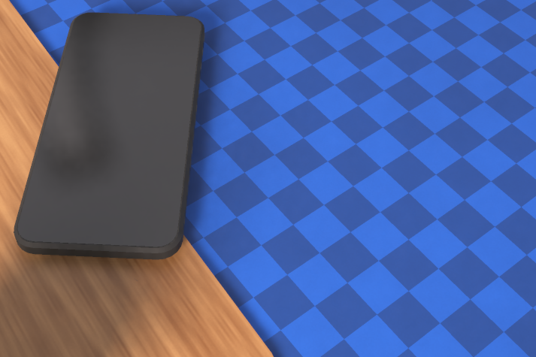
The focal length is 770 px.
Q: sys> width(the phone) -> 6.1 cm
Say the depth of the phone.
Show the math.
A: Physical size = 6.1 cm (as stated)
Endpoints: (42, 127), (192, 143)
Apparent size = sqrt((192 - 42)^2 + (143 - 127)^2) = 151 px
Depth = focal length * physical size / apparent size = 770 * 6.1 / 151 = 31.1 cm
